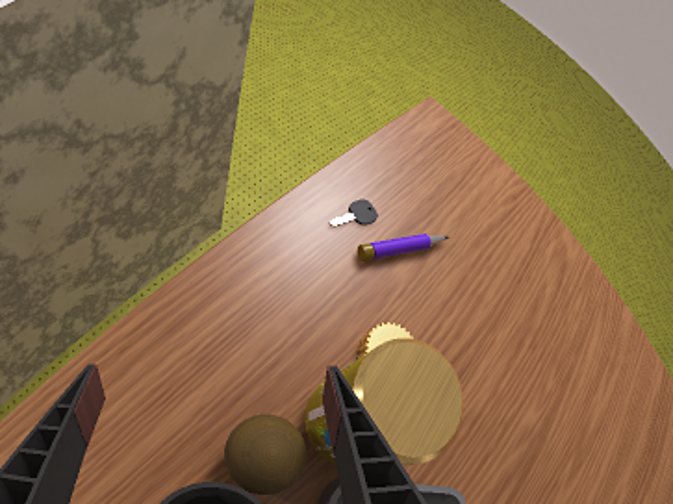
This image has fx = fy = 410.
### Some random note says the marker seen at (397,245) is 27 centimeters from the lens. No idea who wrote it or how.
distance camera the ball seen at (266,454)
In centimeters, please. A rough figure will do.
about 23 centimeters

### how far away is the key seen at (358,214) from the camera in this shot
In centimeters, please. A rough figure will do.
about 41 centimeters

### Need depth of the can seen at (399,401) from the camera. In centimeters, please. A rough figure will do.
about 22 centimeters

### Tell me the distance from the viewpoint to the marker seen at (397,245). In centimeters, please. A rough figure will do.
about 39 centimeters

